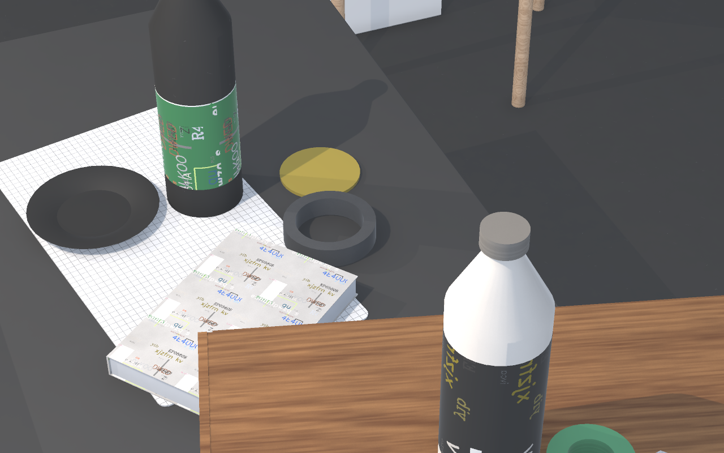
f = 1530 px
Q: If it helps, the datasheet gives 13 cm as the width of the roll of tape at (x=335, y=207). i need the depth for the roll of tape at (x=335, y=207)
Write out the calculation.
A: True size ≈ 13.0 cm (your figure)
Edge pixels: (283, 228), (375, 228)
Size in the image = 375 - 283 = 92 px
Distance = focal length × true size / size in the image = 1530 × 13.0 / 92 = 216.2 cm
